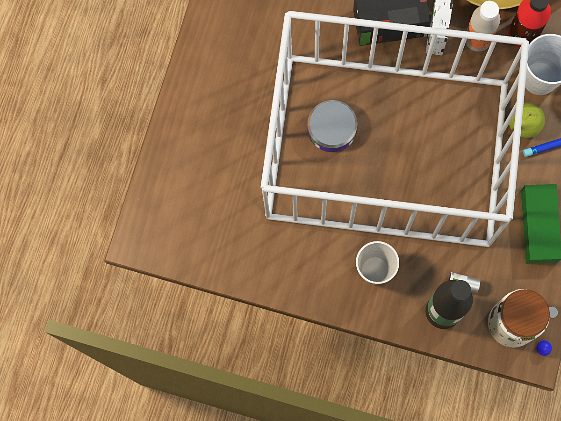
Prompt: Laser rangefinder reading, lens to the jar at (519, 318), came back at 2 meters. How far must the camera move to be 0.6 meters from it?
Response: 1.4 meters

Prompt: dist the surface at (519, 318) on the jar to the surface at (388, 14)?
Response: approx. 0.6 meters

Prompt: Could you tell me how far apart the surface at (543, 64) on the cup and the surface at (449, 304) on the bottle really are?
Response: approx. 0.55 meters

